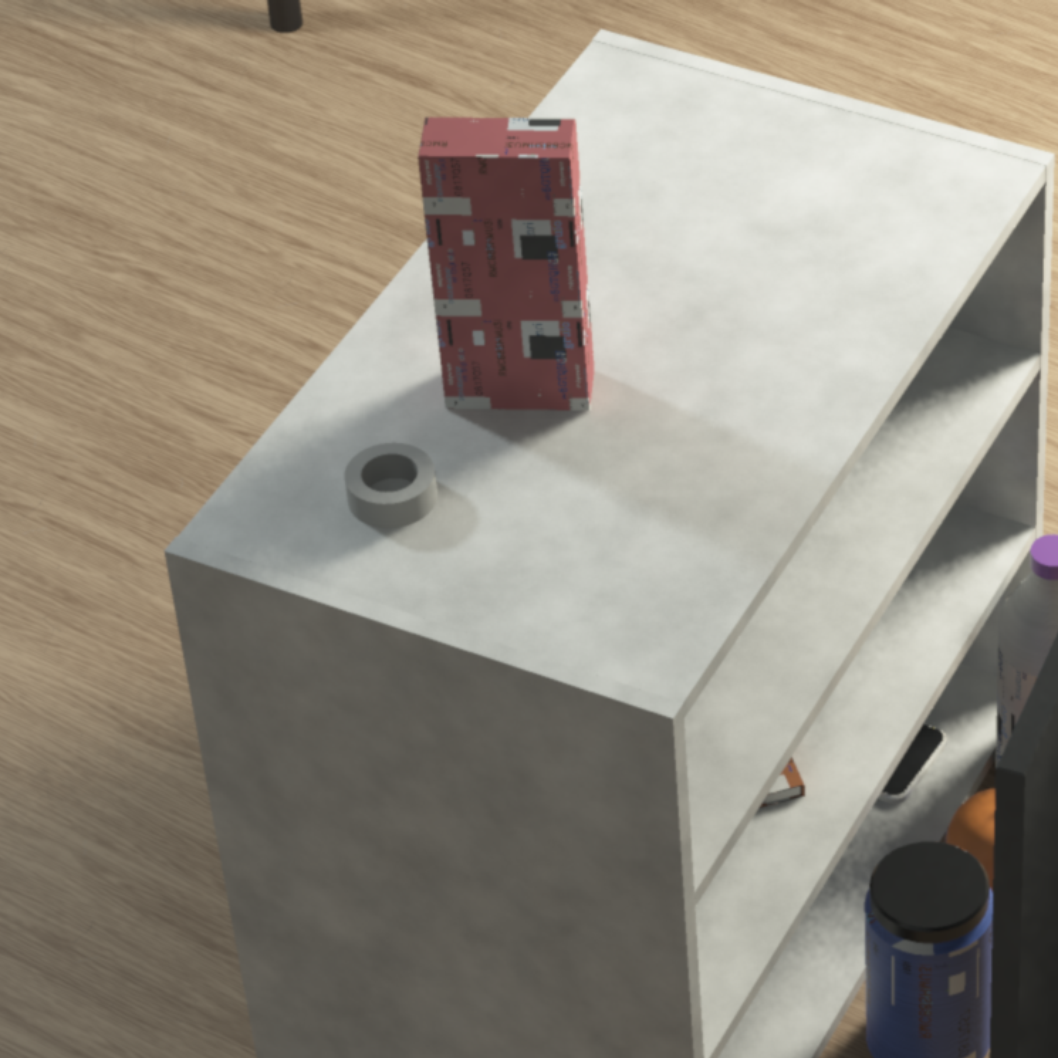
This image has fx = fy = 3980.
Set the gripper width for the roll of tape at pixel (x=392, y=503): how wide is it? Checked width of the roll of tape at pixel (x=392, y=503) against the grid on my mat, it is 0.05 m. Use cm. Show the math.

Physical size ≈ 5.0 cm (given)
No estimate is needed, so the answer is 5.0 cm.
